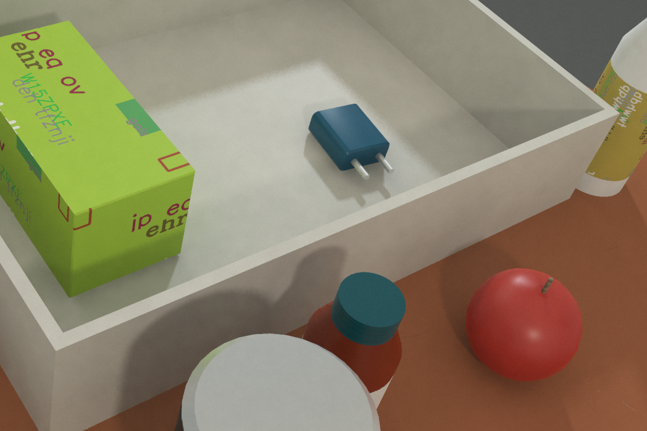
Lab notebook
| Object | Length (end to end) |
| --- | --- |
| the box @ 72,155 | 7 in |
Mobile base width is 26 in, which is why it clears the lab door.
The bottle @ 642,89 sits 27 in from the camera.
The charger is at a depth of 28 in.
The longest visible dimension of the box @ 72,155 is 7 in.
